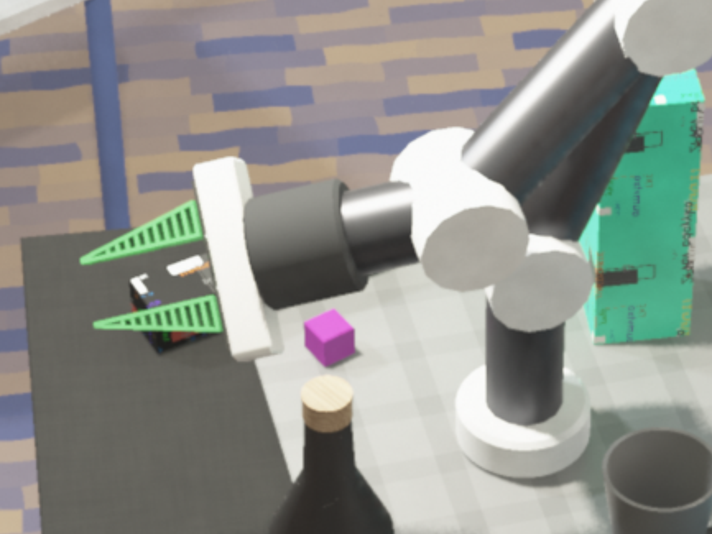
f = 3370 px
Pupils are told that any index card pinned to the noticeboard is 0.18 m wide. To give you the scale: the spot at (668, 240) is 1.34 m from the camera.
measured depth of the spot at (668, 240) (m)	1.34
